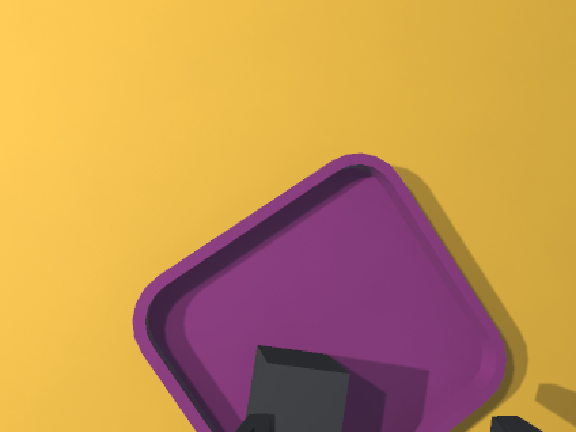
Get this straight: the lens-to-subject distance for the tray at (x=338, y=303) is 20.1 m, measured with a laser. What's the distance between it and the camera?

That 20.1 m doesn't fit this picture. I'd estimate 20.1 cm.

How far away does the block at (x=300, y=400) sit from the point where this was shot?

Around 16.5 cm

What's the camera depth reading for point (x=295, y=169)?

Around 20.4 cm

